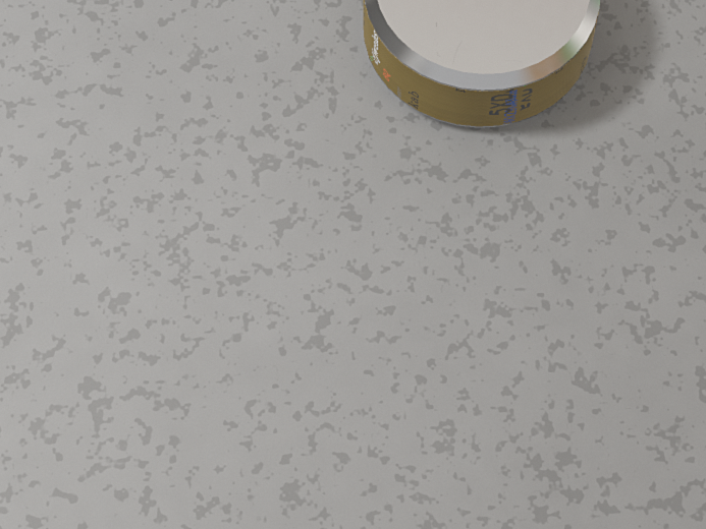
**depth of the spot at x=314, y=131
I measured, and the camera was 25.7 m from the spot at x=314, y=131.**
It looks closer to 25.7 in, so I'd double-check that 25.7 m.

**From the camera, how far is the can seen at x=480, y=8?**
I'd say 25 in.

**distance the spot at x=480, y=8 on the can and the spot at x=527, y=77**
I'd say 1.2 in.

